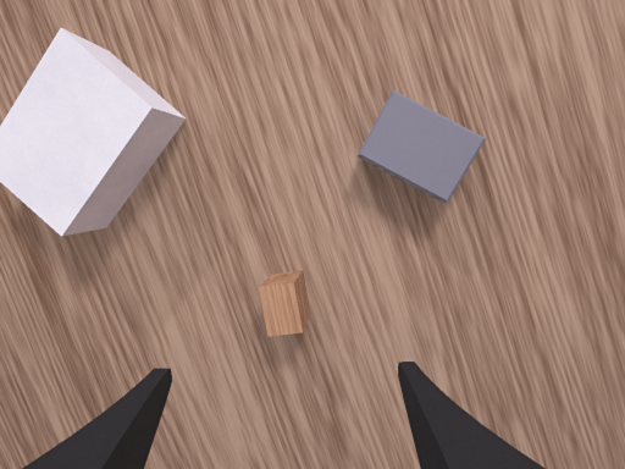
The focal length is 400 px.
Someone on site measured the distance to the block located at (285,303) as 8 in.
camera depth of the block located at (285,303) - 8 in.
